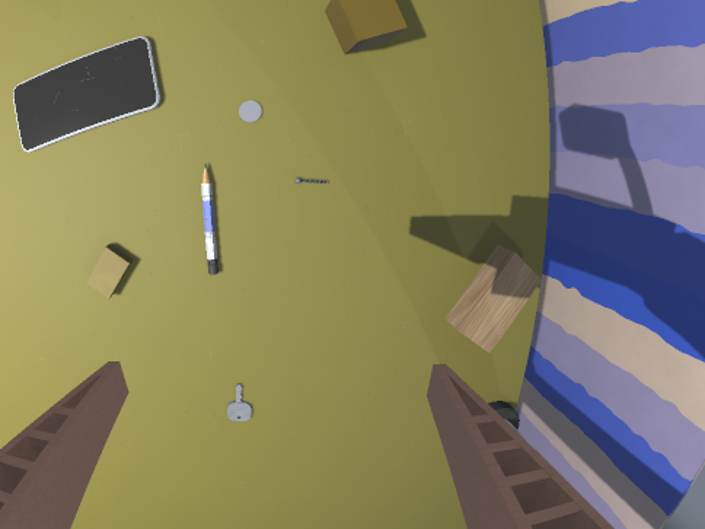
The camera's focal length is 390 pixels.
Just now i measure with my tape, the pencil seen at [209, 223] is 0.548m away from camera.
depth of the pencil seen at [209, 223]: 0.548m
